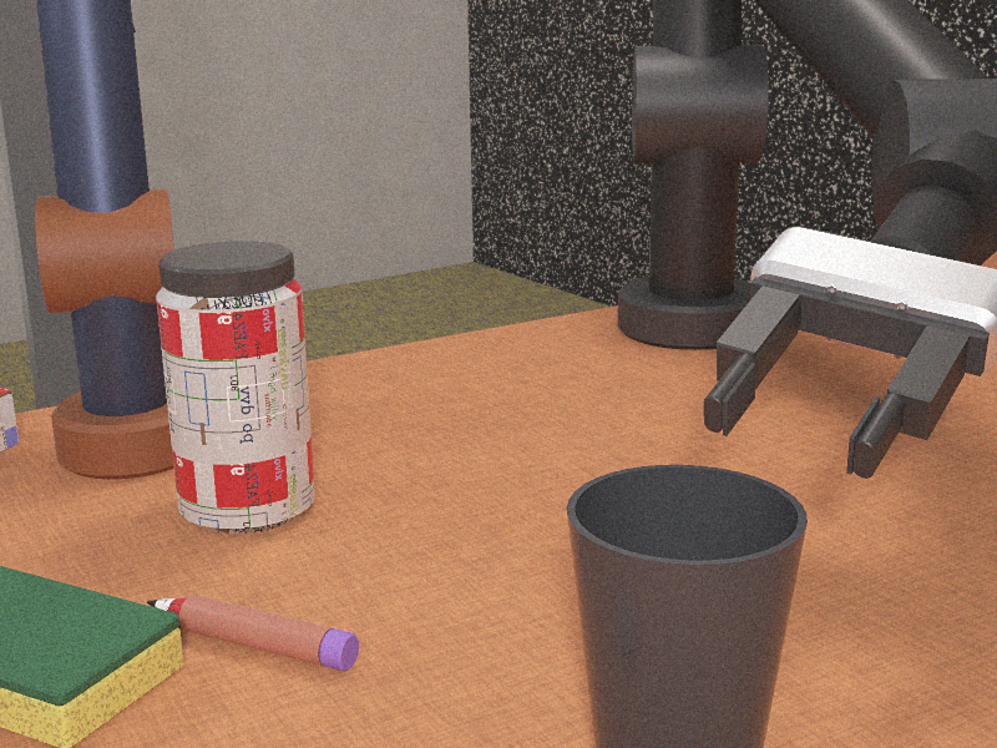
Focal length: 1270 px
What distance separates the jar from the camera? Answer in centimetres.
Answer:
Depth: 66.1 cm.
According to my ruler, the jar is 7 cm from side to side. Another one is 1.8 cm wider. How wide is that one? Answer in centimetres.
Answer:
It works out to 8.8 cm.
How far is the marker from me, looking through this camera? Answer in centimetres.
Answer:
Depth: 53 cm.
